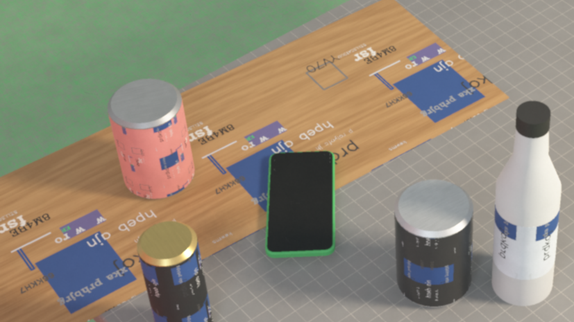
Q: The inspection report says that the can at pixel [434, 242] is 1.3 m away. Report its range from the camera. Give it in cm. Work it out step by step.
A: Distance = 130.0 cm (given)
There's nothing to calculate: the depth is 130.0 cm.
